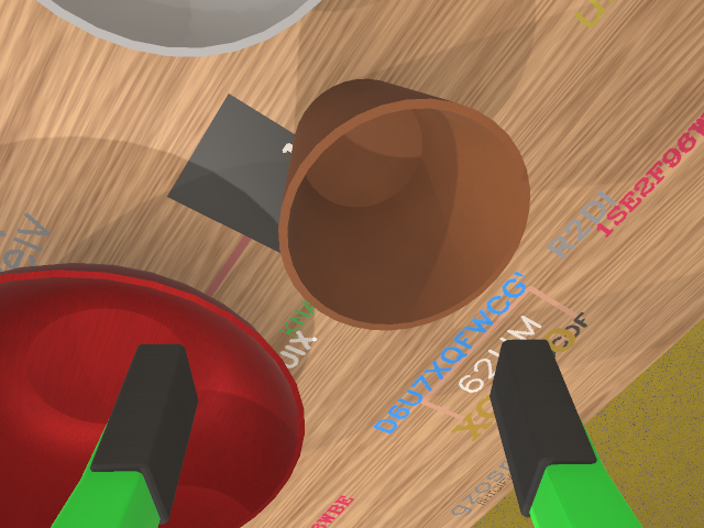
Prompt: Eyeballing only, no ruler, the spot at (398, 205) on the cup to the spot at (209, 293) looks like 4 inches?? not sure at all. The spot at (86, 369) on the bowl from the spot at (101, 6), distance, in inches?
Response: 7.2 inches

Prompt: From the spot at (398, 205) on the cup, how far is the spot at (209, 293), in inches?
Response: 4.2 inches

